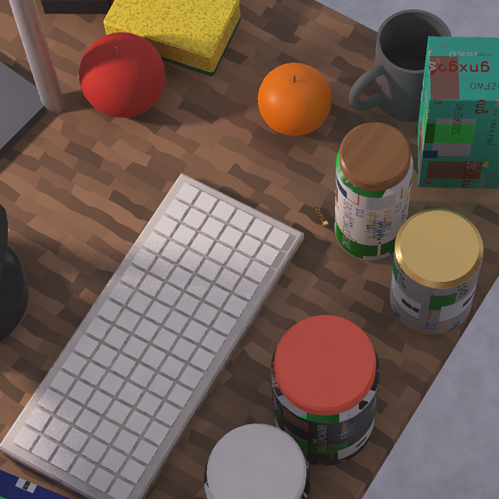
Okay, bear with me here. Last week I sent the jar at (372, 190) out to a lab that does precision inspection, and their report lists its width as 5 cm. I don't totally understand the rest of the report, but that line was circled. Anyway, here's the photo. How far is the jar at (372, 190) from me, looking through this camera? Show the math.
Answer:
Real span = 5.0 cm (given)
Edge pixels: (336, 190), (409, 192)
Span in the image = √((409 - 336)² + (192 - 190)²) = 73 px
Focal length ≈ 1510 px
Distance from the camera = focal length × real span / span in the image = 1510 × 5.0 / 73 = 103.4 cm
